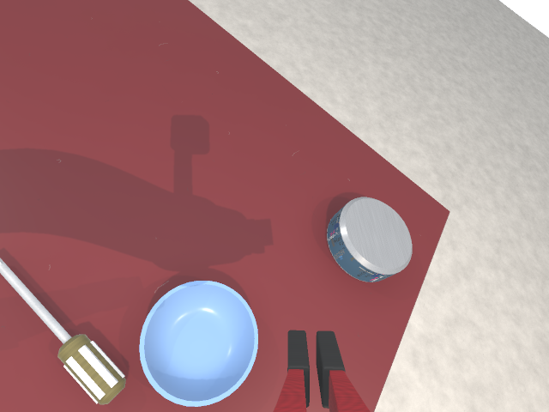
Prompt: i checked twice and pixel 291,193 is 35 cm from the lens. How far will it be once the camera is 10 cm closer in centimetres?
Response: Going by the figure you gave, it's 25 cm.

